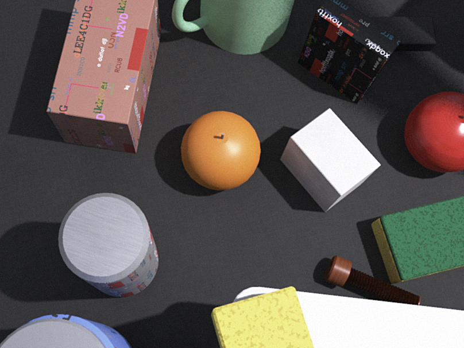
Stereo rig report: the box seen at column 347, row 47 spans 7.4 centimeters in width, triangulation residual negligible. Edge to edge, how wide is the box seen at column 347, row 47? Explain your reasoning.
Physical size = 7.4 cm, as given
No estimate is needed, so the answer is 7.4 cm.
